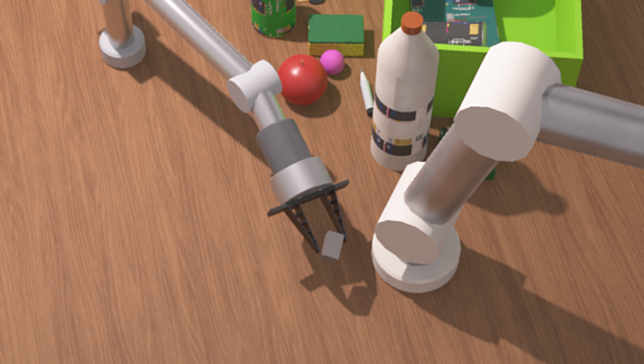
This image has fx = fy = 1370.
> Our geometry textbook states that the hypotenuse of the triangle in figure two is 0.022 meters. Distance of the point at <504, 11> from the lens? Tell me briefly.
2.32 meters.
